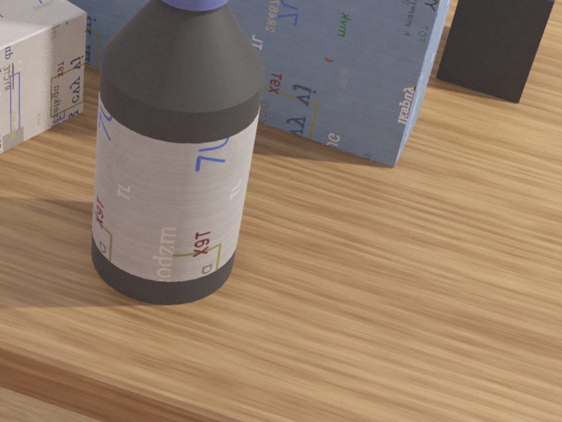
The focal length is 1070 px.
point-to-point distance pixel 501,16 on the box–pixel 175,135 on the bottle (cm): 27.4
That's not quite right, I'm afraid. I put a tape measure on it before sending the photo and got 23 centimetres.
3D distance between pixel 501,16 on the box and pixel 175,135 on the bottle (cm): 23
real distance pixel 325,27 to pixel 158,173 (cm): 13.1
